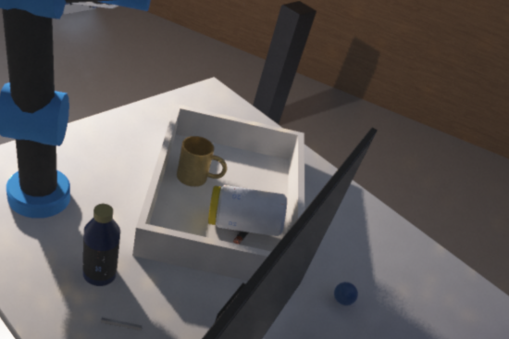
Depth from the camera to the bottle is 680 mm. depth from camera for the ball 770 mm.
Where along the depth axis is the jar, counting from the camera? 801 mm.
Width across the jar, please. 66 mm.
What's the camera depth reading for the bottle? 680 mm.
